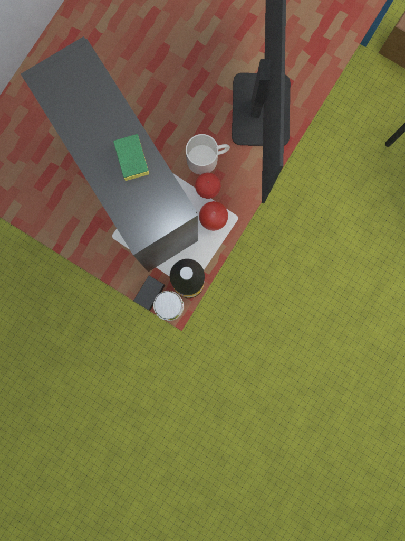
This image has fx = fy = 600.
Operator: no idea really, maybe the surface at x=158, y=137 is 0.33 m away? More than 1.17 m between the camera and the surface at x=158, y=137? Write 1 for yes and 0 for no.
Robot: 1
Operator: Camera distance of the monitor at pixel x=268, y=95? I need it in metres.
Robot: 1.56
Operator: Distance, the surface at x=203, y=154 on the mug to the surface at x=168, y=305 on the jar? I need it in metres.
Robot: 0.47
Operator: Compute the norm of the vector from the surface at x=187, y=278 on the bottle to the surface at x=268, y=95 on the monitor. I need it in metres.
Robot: 0.53
